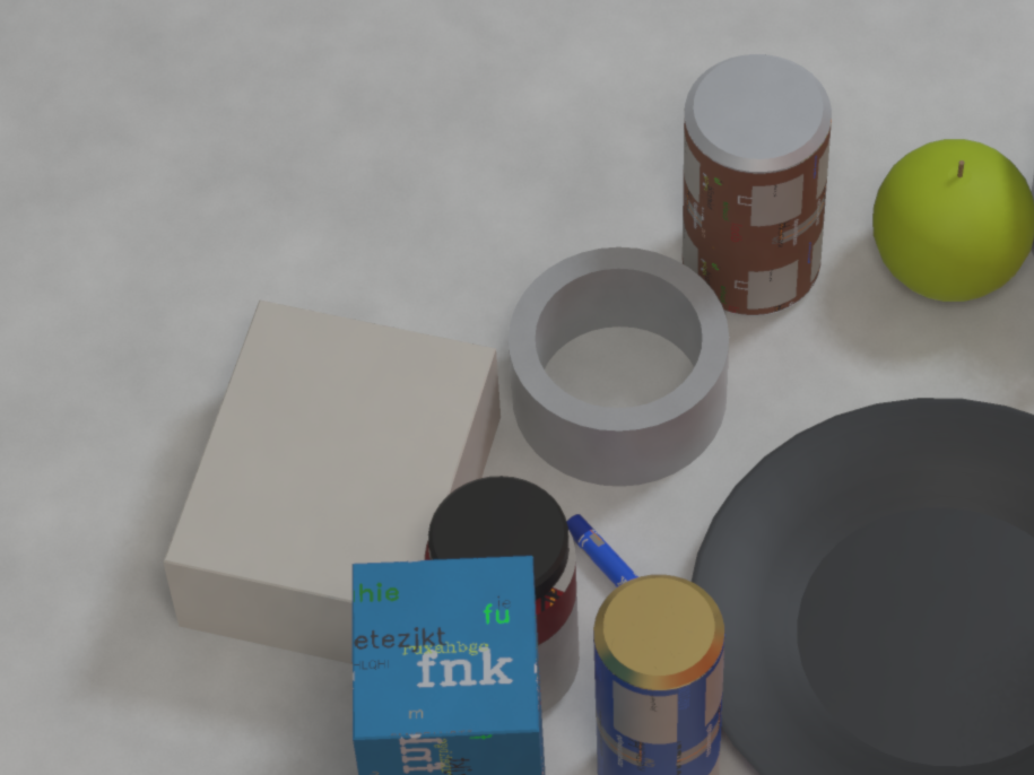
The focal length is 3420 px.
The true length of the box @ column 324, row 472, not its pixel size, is 0.15 m.
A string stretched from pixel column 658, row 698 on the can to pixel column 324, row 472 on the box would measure 0.21 m.
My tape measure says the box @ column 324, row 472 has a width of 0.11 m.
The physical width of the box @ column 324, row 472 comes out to 0.11 m.
